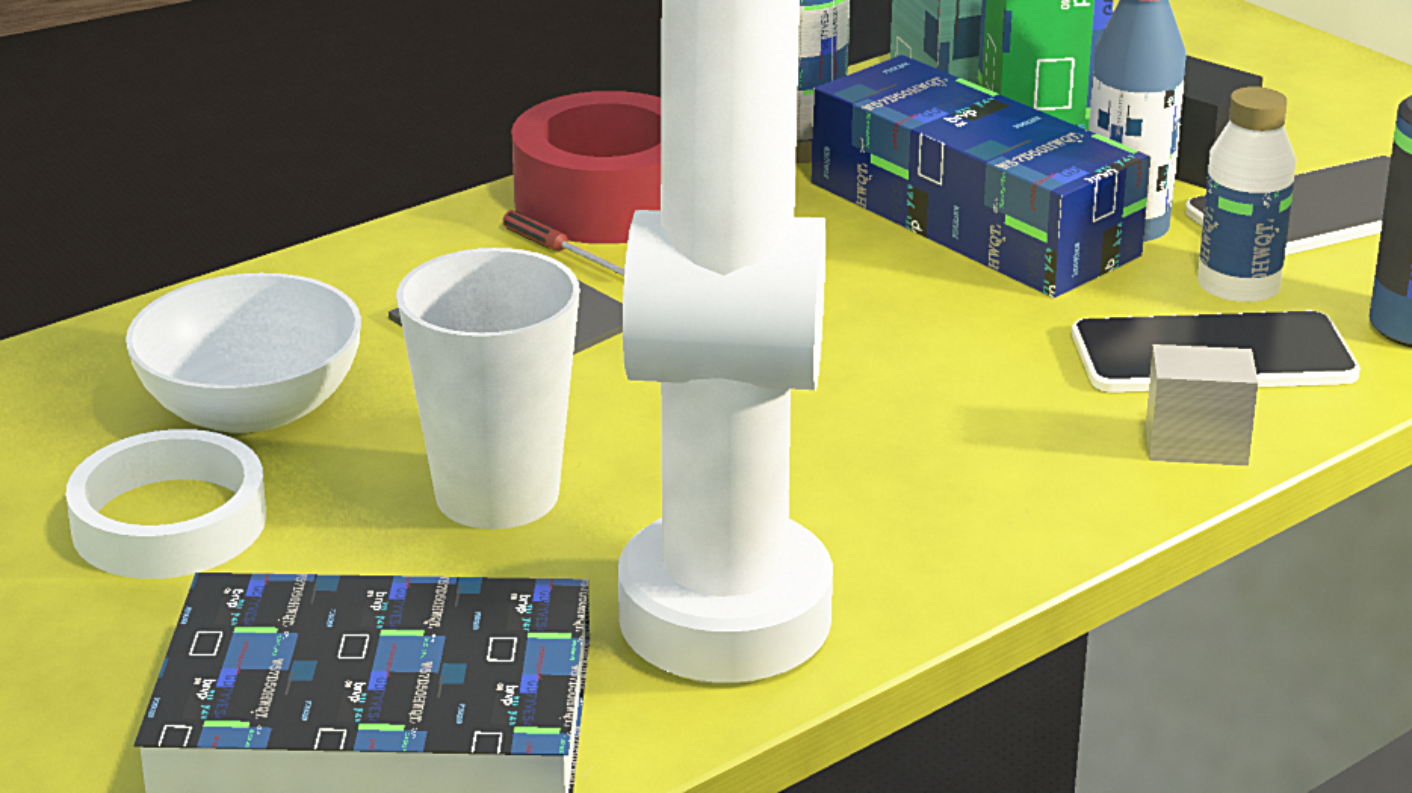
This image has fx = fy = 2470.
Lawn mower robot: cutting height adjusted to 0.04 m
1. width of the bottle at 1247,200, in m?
0.05 m
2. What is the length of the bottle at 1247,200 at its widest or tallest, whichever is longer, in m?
0.12 m
